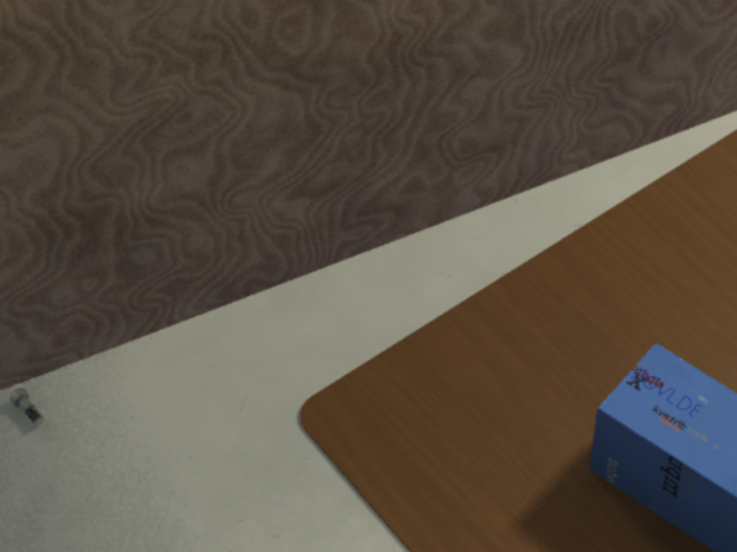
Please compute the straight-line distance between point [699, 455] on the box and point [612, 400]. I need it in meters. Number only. 0.07
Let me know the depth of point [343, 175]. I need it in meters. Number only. 2.1
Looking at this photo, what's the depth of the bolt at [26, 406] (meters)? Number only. 1.6
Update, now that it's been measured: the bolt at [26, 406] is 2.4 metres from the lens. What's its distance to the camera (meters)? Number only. 2.4
